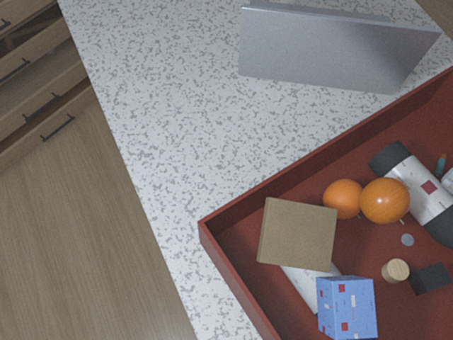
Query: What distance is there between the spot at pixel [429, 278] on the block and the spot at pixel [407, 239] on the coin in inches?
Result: ~3.6 inches
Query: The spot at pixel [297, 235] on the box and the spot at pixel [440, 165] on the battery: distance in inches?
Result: ~15.2 inches
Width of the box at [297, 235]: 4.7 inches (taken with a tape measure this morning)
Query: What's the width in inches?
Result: 4.7 inches
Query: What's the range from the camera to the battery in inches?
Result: ~32.5 inches
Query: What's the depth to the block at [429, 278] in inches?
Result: ~27.3 inches
